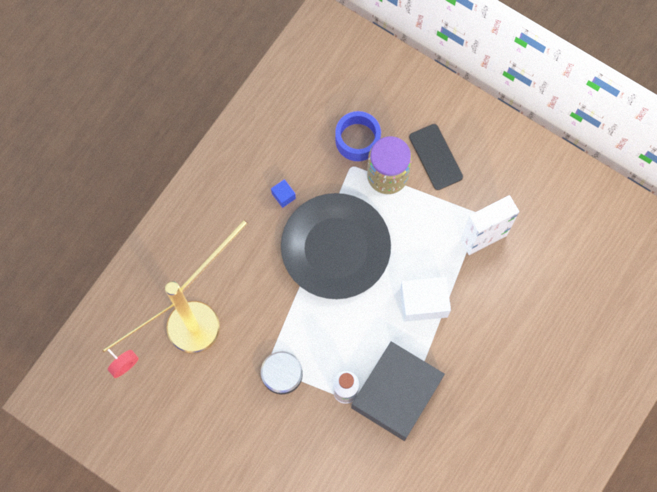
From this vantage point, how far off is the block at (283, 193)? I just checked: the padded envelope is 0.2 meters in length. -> 2.54 meters
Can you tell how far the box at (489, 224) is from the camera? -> 2.37 meters
